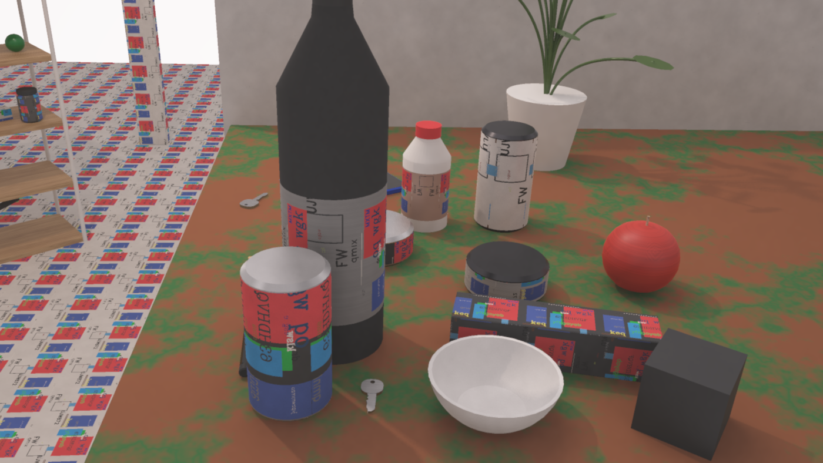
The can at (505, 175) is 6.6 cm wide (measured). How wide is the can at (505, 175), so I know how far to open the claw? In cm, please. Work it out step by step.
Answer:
Real size = 6.6 cm (from the question)
No estimate is needed, so the answer is 6.6 cm.
